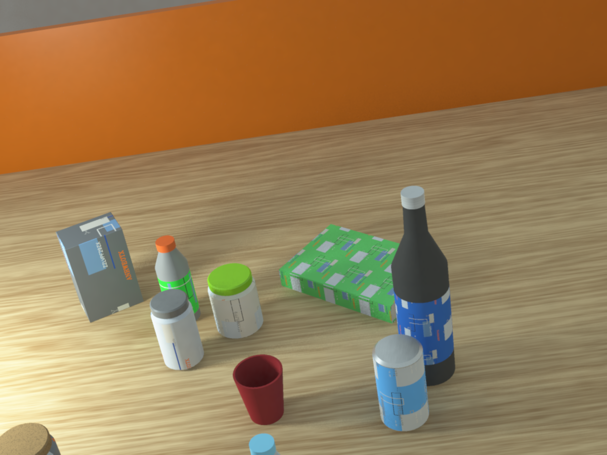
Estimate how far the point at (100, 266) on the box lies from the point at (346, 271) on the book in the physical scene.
0.4 m
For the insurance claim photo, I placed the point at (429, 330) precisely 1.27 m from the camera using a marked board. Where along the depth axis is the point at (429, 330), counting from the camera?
1.27 m
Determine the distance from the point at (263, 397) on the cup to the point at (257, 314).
0.22 m
